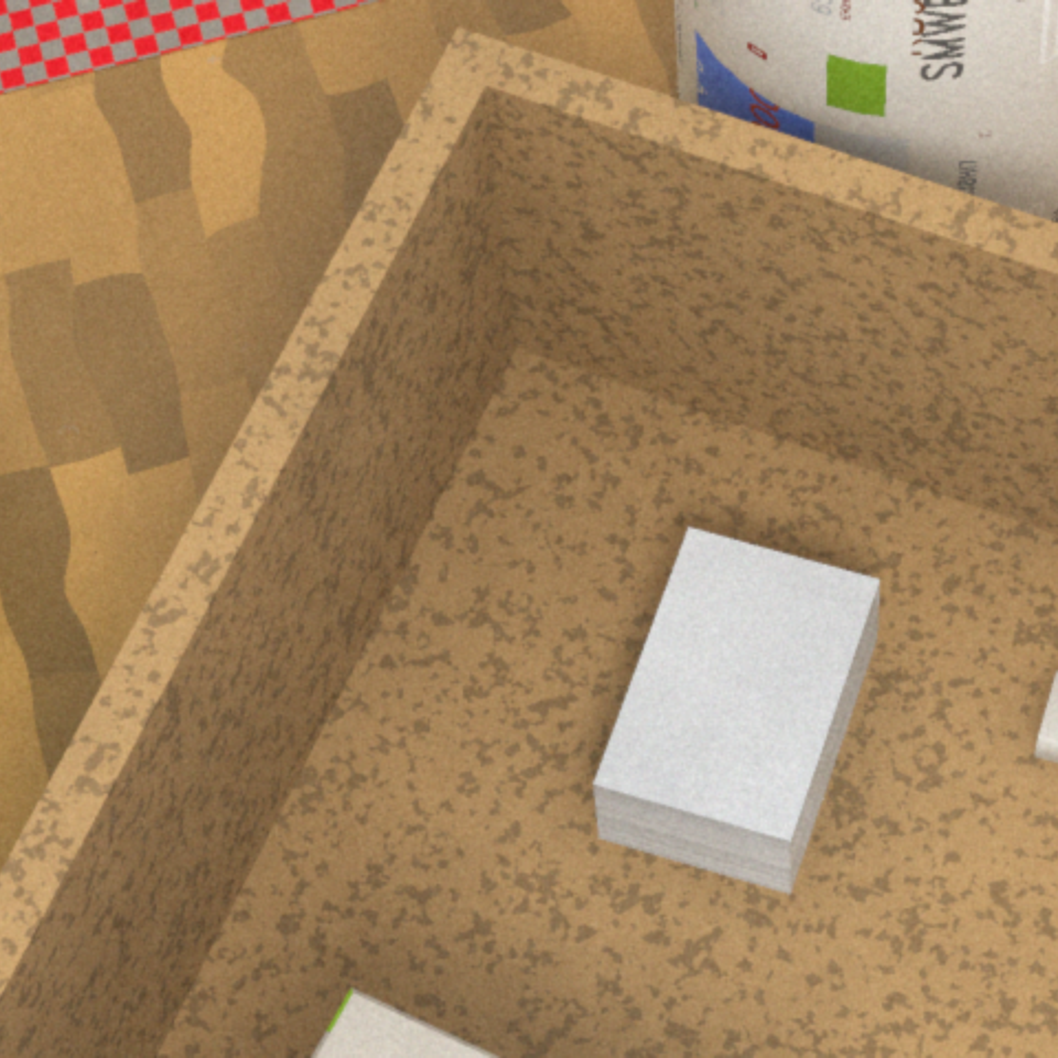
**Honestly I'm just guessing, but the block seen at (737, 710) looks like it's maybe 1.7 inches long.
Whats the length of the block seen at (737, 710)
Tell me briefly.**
Approximately 1.9 inches.

